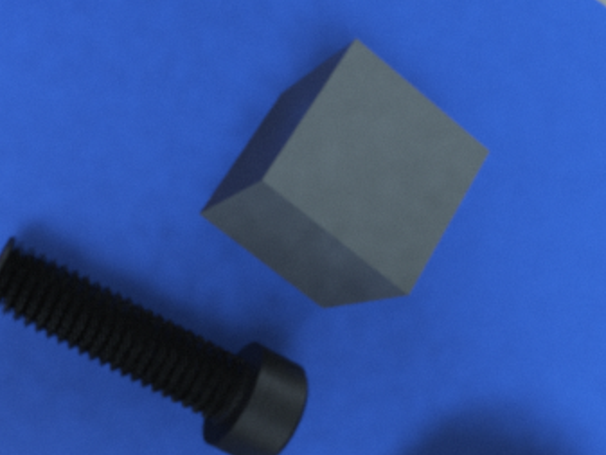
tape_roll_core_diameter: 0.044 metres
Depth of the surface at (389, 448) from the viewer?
0.221 metres
